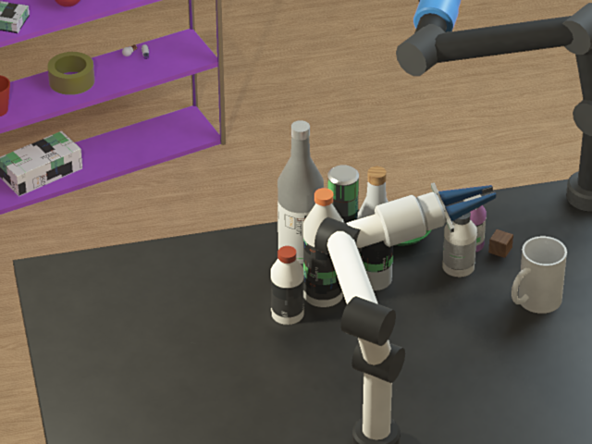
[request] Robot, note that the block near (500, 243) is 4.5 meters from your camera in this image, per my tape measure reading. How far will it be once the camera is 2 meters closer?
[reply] That comes to 2.5 meters.
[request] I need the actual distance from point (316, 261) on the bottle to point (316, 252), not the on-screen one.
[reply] 0.02 meters
